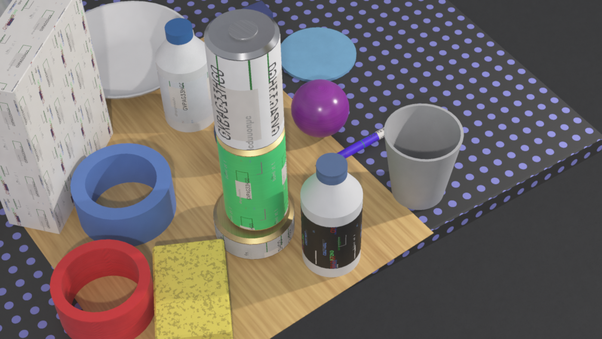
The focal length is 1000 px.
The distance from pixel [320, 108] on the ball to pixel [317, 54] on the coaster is 15.7 centimetres.
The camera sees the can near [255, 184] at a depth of 97.1 centimetres.
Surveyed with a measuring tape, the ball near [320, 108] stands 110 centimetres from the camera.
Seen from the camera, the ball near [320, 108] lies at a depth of 110 centimetres.
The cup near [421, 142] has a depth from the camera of 108.2 centimetres.
